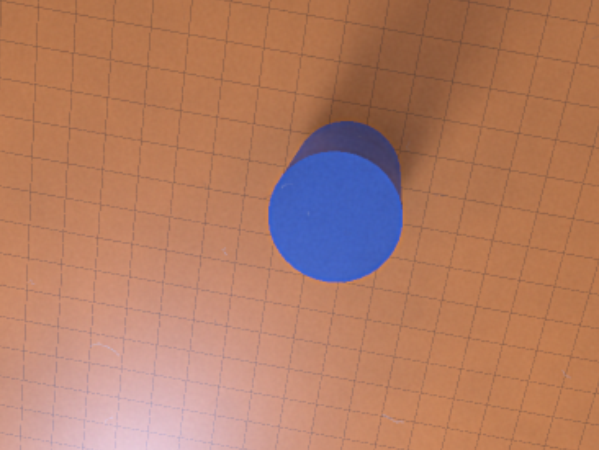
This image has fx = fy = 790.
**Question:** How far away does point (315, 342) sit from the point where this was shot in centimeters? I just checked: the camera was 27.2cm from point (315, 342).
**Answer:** 27.2 cm from the camera.

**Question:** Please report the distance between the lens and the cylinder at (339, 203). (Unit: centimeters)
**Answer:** The depth is 20.2 cm.

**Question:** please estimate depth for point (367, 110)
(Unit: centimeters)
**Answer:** 24.9 cm from the camera.

